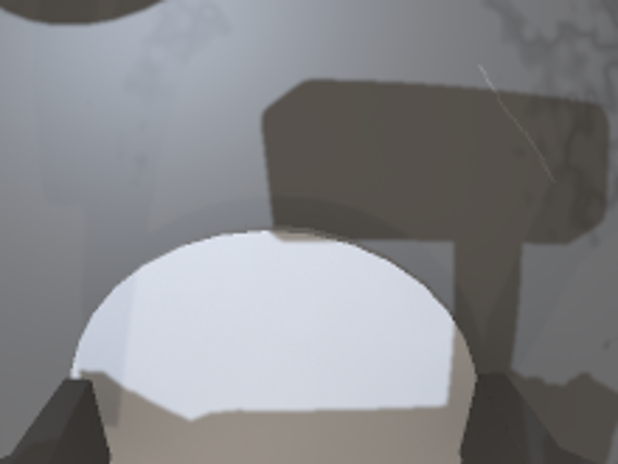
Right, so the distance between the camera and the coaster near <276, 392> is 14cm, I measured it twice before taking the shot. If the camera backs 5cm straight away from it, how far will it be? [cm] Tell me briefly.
Going by the figure you gave, it's 19cm.
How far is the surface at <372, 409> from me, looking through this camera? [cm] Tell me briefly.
The surface at <372, 409> has a depth from the camera of 14.3cm.
